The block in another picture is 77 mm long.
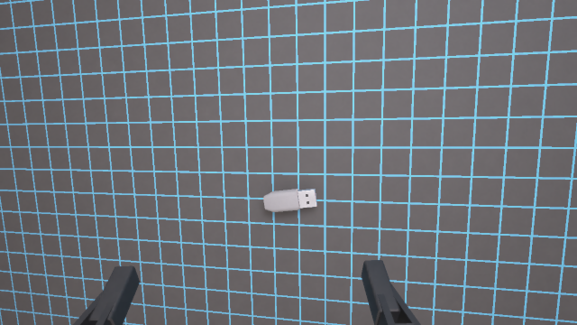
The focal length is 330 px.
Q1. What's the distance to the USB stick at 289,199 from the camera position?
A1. 226 mm

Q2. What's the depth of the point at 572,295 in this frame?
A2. 211 mm

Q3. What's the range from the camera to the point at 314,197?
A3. 226 mm

